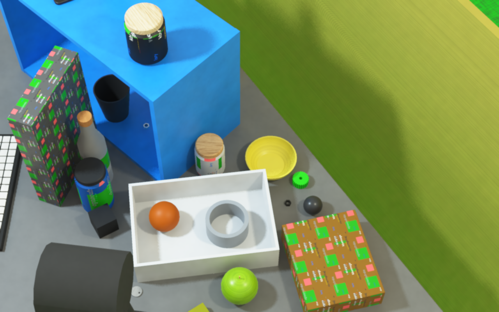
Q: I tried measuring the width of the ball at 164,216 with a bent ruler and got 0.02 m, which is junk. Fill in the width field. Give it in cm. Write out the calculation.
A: Depth ≈ 179.0 cm
Endpoints: (150, 223), (178, 209)
Size in pixels = √((178 - 150)² + (223 - 209)²) = 31 px
Focal length ≈ 830 px
Actual size = depth · size in pixels / focal length = 179.0 · 31 / 830 = 6.7 cm
